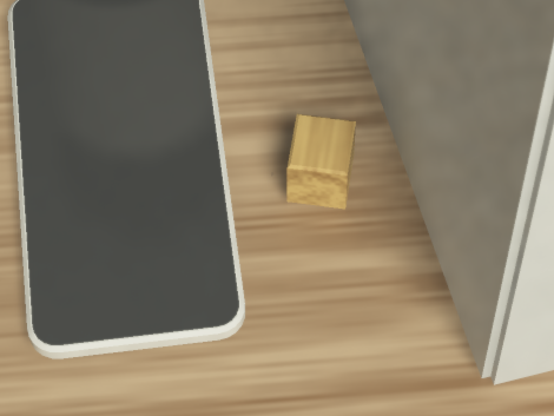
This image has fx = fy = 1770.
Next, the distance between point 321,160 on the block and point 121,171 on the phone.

About 7.6 cm.

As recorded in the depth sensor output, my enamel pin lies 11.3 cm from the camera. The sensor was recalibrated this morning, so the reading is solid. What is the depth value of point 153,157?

I'd say 66.3 cm.

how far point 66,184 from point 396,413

Roughly 15 cm in a straight line.

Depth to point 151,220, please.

Its depth is about 64.9 cm.

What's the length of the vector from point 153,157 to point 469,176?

Around 14.1 cm, point to point.

